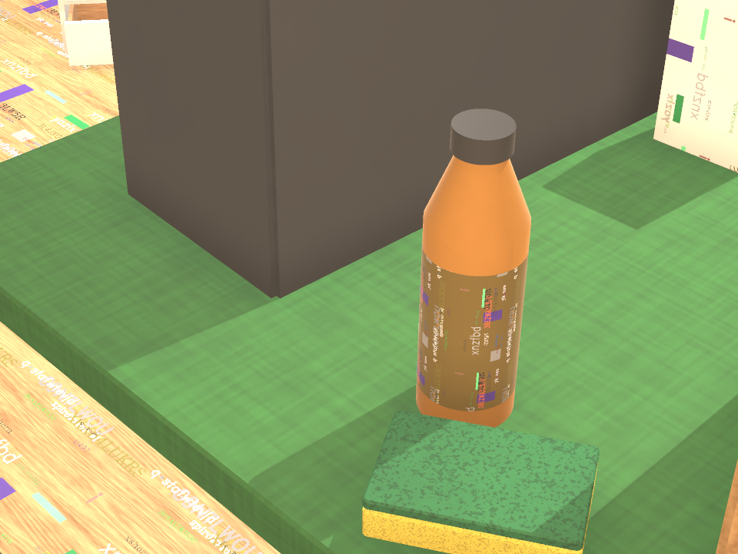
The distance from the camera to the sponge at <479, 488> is 616 millimetres.
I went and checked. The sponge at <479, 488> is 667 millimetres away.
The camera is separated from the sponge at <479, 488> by 667 millimetres.
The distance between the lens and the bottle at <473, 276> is 678 millimetres.
